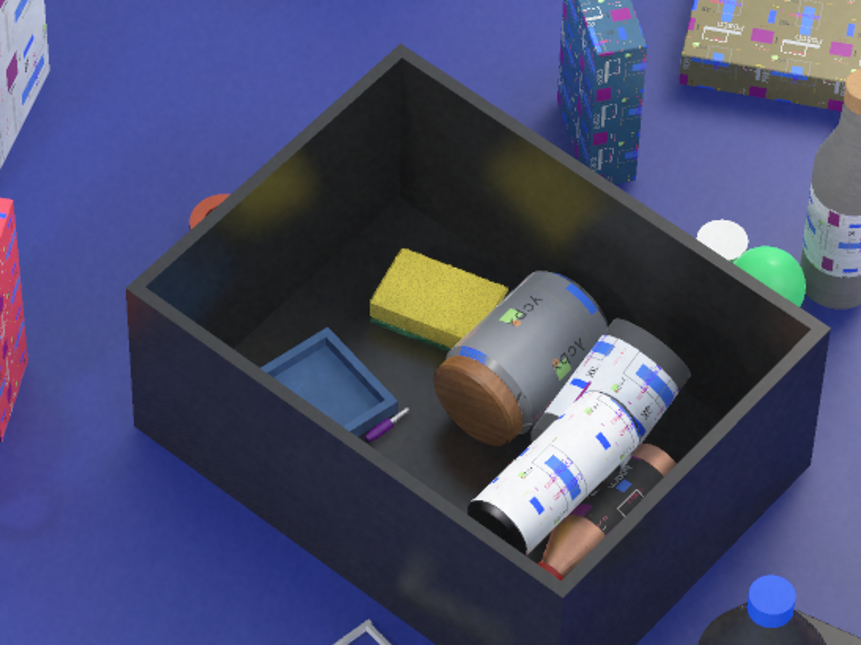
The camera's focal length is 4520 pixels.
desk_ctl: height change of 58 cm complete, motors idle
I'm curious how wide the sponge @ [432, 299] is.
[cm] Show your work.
Distance ≈ 337.6 cm
Edge pixels: (382, 282), (480, 320)
Size in the image = √((480 - 382)² + (320 - 282)²) = 105 px
True size = distance × size in the image / focal length = 337.6 × 105 / 4520 = 7.8 cm
